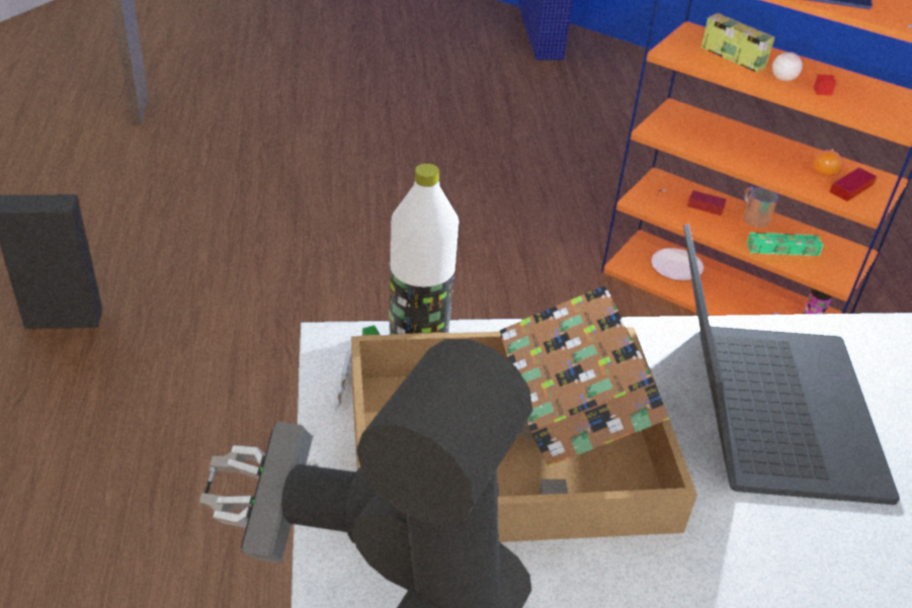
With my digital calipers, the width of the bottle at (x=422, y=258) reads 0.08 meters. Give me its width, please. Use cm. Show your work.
Physical size = 8.0 cm (as stated)
No estimate is needed, so the answer is 8.0 cm.
